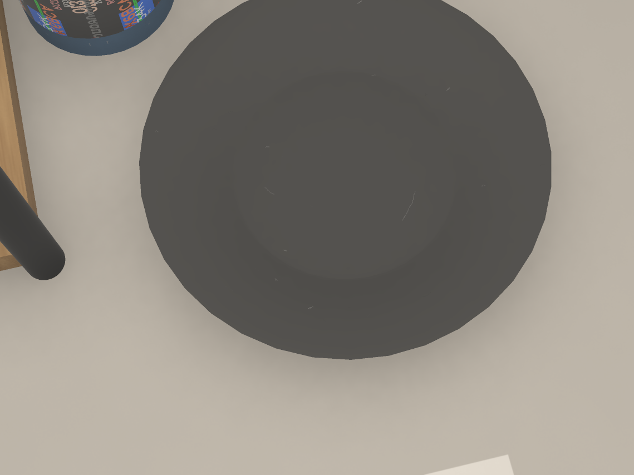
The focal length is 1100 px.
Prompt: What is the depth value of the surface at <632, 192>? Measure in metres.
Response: The range from the camera to the surface at <632, 192> is 0.438 m.

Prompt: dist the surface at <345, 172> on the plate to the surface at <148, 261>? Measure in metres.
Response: The direct distance between the surface at <345, 172> on the plate and the surface at <148, 261> works out to 0.085 m.

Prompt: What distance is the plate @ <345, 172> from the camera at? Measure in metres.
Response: In camera coordinates, the plate @ <345, 172> has a depth of 0.438 m.

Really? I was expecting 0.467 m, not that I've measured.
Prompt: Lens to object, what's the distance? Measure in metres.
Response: The depth of the plate @ <345, 172> is 0.438 m.

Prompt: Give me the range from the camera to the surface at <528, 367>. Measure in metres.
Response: The depth of the surface at <528, 367> is 0.416 m.

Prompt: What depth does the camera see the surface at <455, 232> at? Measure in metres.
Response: Measured from the camera, the surface at <455, 232> is 0.426 m away.

